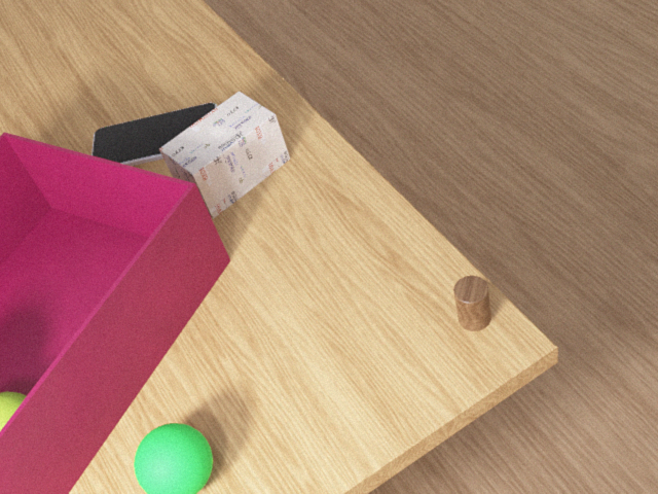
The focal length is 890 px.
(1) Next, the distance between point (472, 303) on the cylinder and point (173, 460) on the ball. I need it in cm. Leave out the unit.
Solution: 29
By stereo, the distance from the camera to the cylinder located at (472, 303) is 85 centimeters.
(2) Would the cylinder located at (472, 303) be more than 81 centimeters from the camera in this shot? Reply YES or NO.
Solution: YES.
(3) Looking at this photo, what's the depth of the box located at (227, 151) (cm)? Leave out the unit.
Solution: 102
